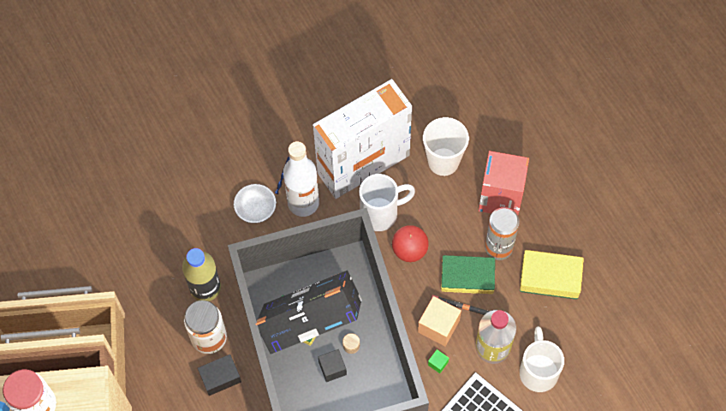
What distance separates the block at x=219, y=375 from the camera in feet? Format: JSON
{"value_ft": 8.4}
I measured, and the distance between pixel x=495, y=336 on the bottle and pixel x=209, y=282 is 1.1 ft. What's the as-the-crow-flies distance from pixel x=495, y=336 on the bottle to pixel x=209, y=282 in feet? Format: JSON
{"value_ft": 1.1}
